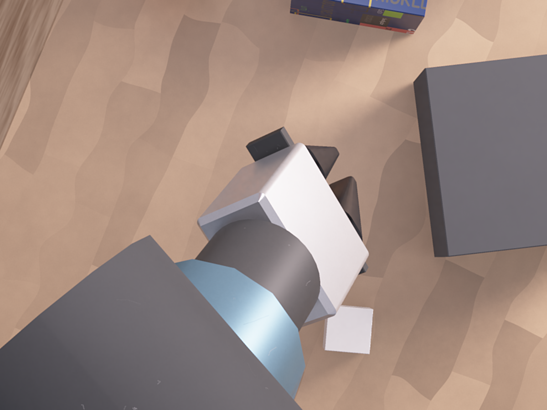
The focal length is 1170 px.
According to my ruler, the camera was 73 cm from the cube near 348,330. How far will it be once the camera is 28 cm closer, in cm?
45 cm

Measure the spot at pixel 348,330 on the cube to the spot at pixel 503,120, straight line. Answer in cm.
approx. 16 cm

